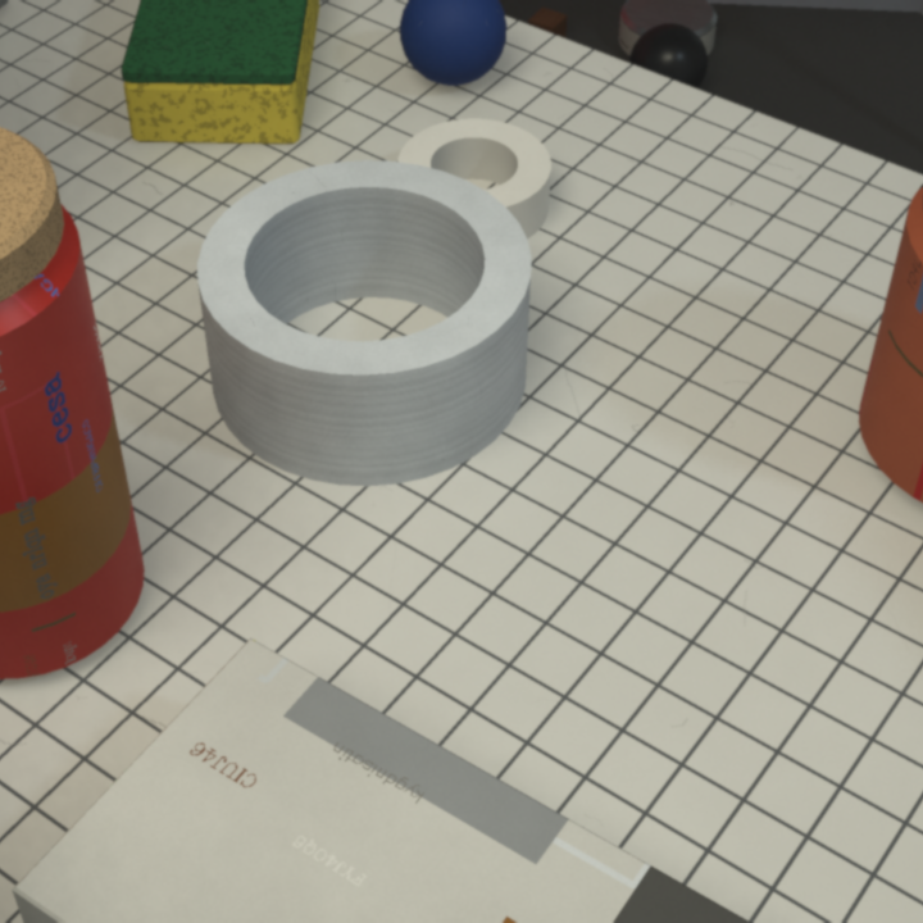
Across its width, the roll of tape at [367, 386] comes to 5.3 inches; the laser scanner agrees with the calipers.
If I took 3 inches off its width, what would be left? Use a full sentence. That would be 2.3 inches.
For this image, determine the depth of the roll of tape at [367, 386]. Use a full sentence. The roll of tape at [367, 386] has a depth from the camera of 26.7 inches.
